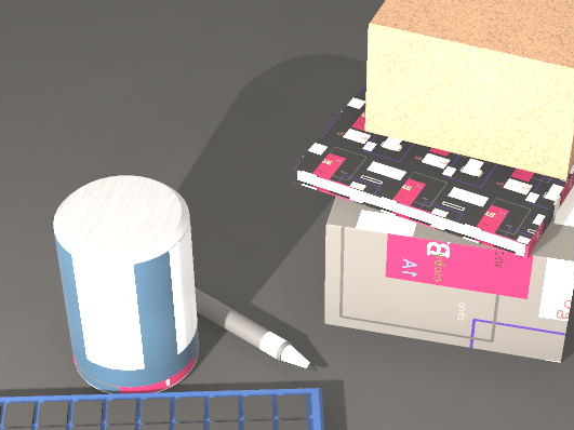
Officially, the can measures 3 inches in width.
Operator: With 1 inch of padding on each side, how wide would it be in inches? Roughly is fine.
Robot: 5 inches
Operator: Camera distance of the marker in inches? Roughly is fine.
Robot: 37 inches
